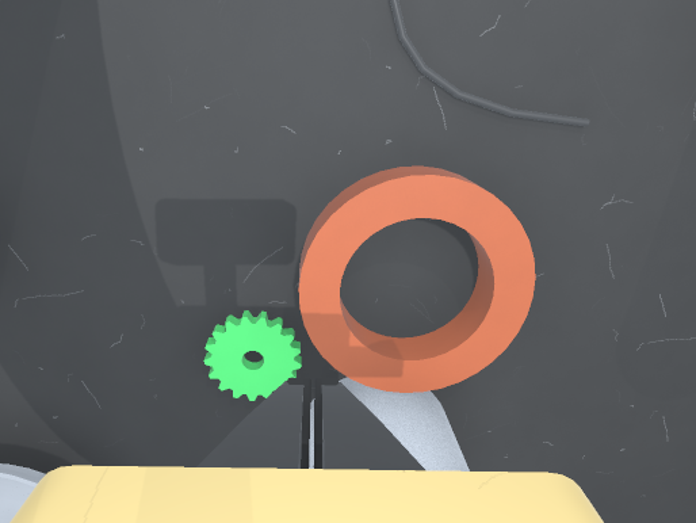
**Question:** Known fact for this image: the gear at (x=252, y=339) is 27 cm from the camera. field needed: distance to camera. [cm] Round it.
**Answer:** 27 cm

